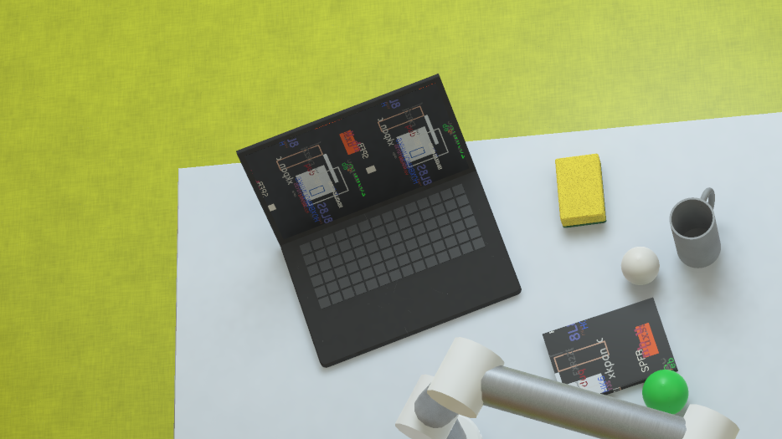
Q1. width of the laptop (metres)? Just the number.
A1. 0.32

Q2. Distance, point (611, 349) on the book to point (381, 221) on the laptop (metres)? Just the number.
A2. 0.41

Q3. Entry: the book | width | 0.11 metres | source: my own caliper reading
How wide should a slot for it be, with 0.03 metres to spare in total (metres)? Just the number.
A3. 0.14

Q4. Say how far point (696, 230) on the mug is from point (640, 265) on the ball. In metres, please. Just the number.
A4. 0.11

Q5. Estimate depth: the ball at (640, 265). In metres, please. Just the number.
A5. 3.7

